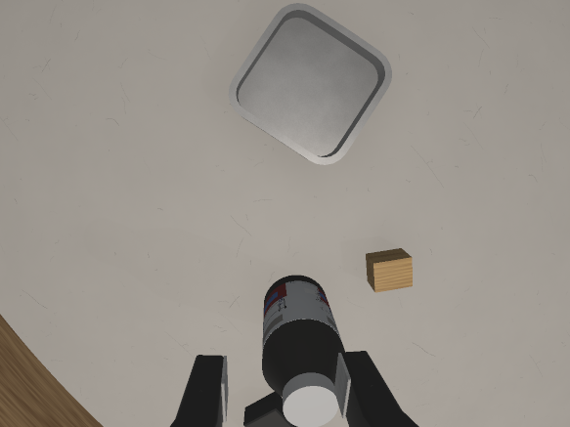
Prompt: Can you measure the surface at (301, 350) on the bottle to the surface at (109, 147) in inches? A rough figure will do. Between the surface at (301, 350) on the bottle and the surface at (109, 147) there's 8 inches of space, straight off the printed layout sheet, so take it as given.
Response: 8 inches

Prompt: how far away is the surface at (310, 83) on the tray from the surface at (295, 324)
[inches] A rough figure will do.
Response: 7 inches

